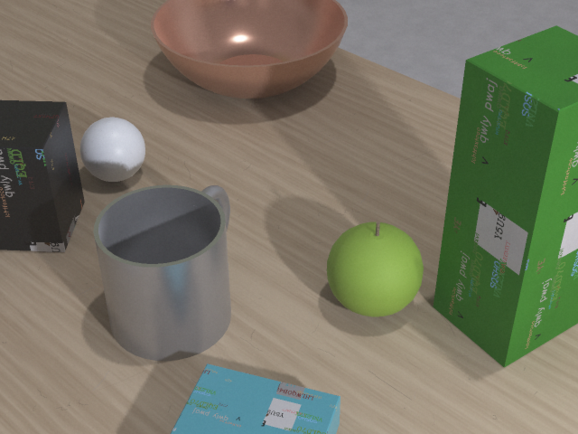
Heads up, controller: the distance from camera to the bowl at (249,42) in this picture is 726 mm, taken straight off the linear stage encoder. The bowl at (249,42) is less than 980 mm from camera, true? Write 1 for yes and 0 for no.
1
